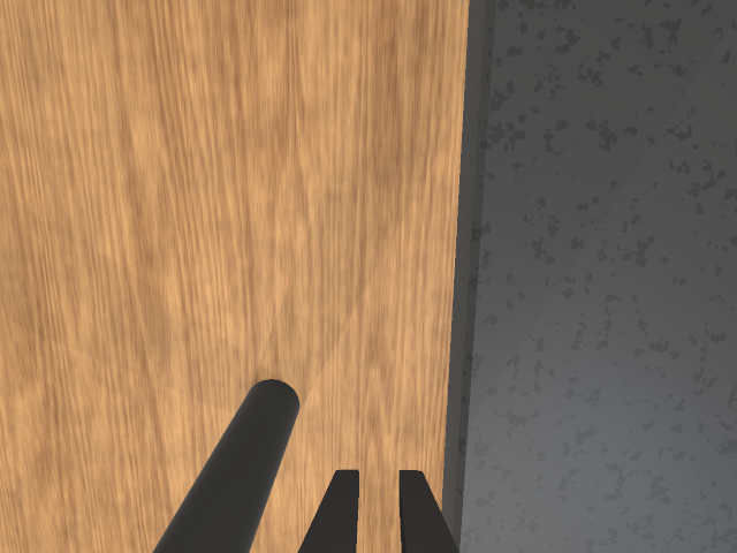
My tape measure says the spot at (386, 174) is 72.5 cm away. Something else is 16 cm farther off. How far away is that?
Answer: It works out to 88.5 cm.
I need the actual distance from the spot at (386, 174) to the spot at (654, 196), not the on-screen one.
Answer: I get 62.2 cm.
